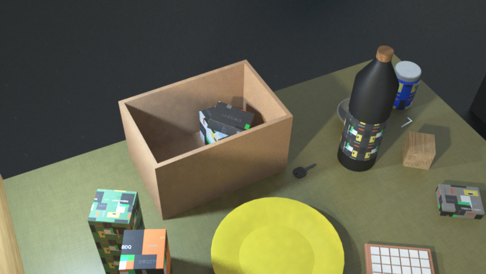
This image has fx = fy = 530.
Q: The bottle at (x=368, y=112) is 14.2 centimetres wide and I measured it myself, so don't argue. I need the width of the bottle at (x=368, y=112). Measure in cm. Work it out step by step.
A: Real span = 14.2 cm (your figure)
There's nothing to calculate: the width is 14.2 cm.
